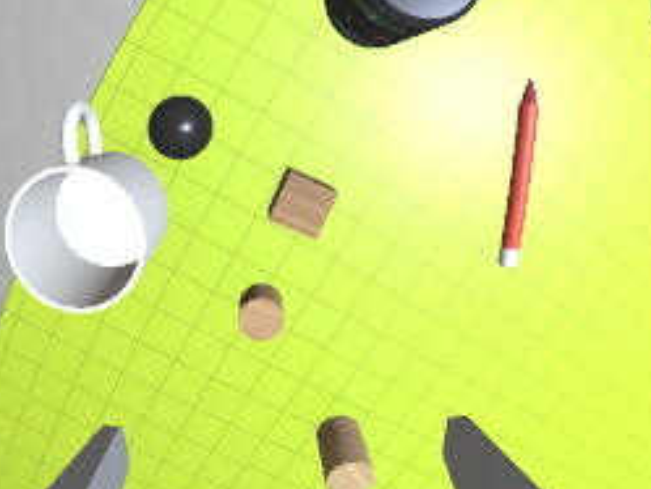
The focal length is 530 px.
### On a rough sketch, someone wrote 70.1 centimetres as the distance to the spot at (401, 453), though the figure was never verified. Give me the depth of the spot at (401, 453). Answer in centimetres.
44.7 centimeters.

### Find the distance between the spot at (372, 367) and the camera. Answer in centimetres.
41.9 centimeters.

